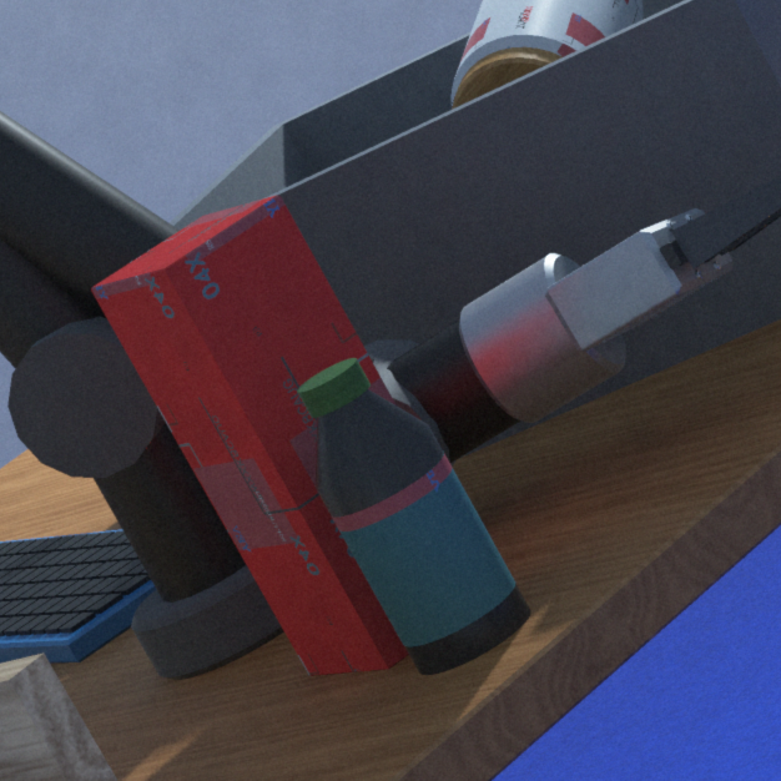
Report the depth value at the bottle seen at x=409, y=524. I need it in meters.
Measured from the camera, the bottle seen at x=409, y=524 is 1.86 m away.
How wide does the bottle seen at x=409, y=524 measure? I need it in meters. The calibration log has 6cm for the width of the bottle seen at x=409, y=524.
The bottle seen at x=409, y=524 measures 0.06 m across.
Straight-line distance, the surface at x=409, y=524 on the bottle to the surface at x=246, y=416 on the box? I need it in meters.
Between the surface at x=409, y=524 on the bottle and the surface at x=246, y=416 on the box, the distance is 0.11 m.
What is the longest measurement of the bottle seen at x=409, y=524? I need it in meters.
The span of the bottle seen at x=409, y=524 along its longest direction is 0.15 m.
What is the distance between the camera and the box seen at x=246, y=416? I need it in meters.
The distance between the lens and the box seen at x=246, y=416 is 2.03 m.
